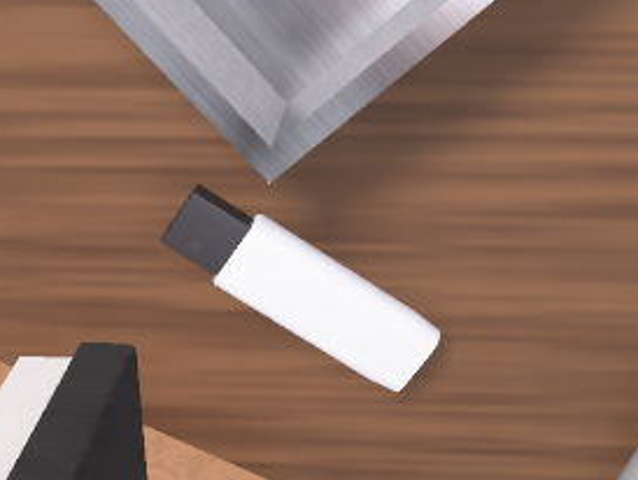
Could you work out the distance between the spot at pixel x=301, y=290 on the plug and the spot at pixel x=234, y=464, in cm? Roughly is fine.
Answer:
roughly 5 cm
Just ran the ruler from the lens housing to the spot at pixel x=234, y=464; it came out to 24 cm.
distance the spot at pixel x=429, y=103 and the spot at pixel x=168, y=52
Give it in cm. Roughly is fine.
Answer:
roughly 5 cm
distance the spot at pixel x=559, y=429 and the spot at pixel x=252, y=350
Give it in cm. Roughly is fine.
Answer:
roughly 6 cm
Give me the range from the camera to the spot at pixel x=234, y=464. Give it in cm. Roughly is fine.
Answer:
24 cm
